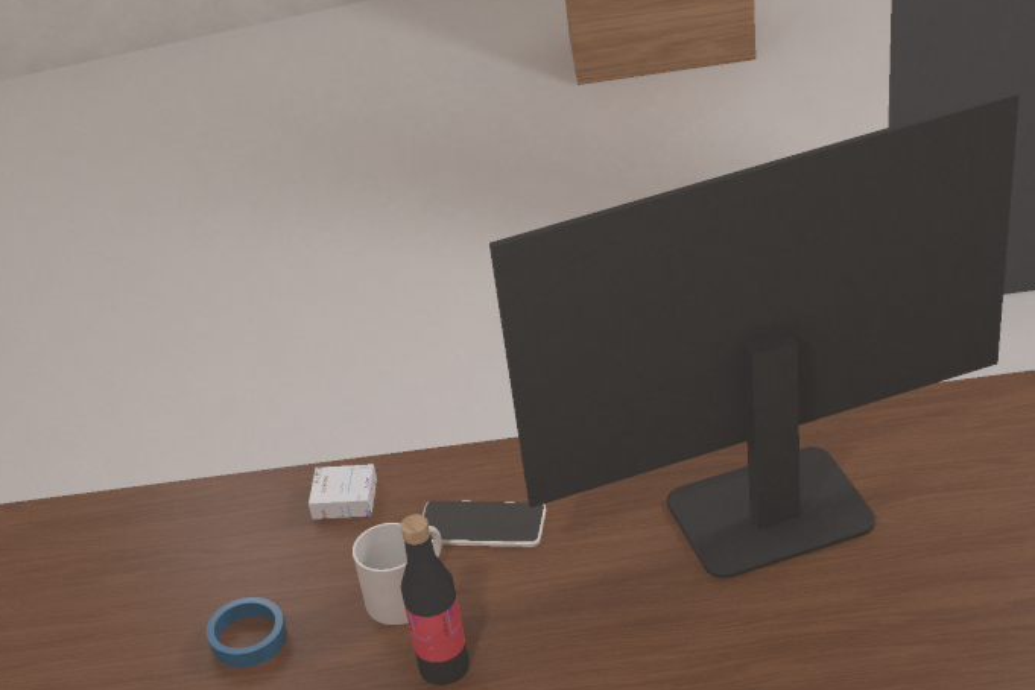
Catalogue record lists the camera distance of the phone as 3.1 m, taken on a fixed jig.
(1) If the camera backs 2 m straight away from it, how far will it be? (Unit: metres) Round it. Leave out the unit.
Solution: 5.1
